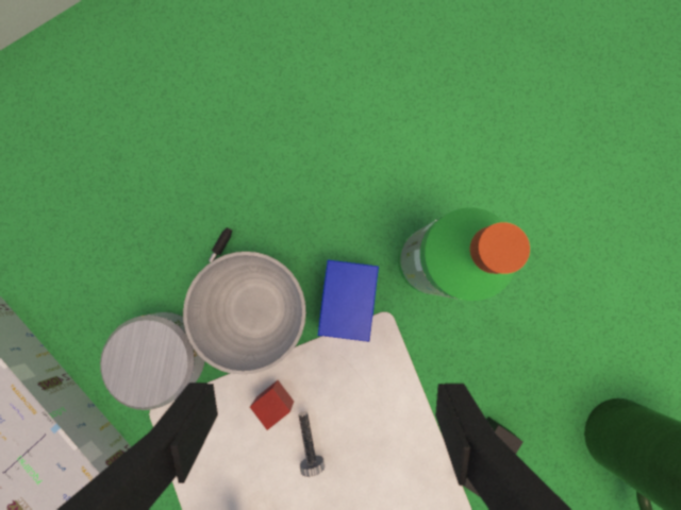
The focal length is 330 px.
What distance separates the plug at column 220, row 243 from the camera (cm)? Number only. 33.4
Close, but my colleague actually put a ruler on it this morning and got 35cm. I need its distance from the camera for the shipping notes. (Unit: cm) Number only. 35
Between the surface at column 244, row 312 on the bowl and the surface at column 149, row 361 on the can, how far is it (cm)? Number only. 9.6
